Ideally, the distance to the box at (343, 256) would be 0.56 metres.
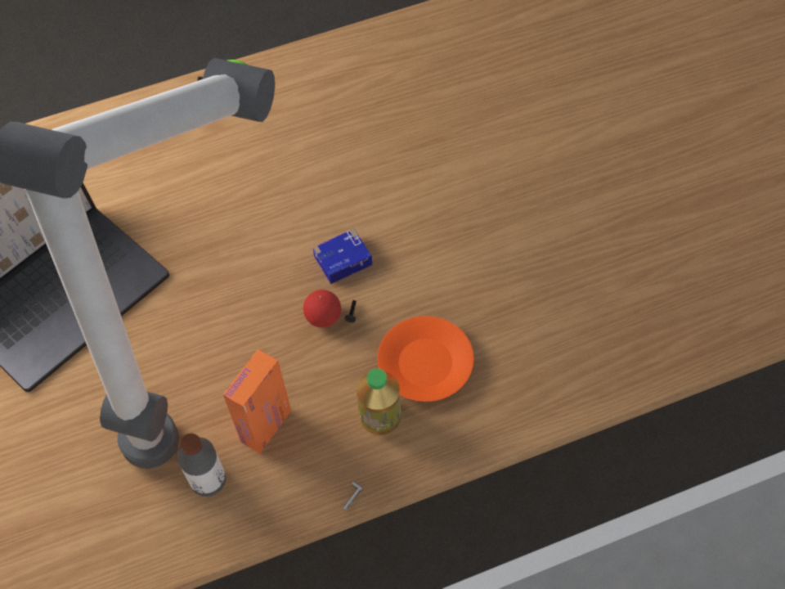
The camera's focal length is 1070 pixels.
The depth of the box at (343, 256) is 1.89 metres.
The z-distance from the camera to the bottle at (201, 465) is 1.61 metres.
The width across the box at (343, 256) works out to 0.09 metres.
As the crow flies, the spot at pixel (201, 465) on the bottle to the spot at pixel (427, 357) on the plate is 0.43 metres.
